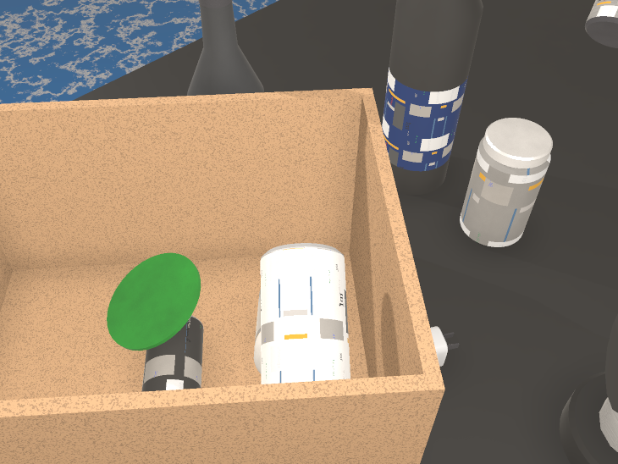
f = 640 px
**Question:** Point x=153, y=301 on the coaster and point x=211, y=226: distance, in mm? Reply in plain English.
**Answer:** As the crow flies, point x=153, y=301 on the coaster to point x=211, y=226 is 109 mm.

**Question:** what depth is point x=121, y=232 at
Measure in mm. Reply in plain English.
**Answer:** Point x=121, y=232 sits 676 mm from the camera.

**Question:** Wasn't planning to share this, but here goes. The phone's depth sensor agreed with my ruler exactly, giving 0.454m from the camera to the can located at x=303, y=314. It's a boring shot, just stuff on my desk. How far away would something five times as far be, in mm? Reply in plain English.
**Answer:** It works out to 2270 mm.

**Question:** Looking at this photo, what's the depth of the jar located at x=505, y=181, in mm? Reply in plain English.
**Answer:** Relative to the camera, the jar located at x=505, y=181 sits at a depth of 658 mm.

